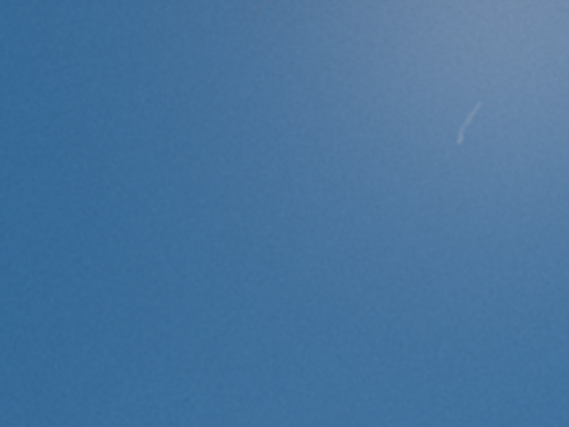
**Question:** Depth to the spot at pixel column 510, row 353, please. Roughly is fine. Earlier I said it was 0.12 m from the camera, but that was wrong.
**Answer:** The spot at pixel column 510, row 353 sits about 0.19 m away.

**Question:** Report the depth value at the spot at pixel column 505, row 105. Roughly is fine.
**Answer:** Roughly 0.19 m.

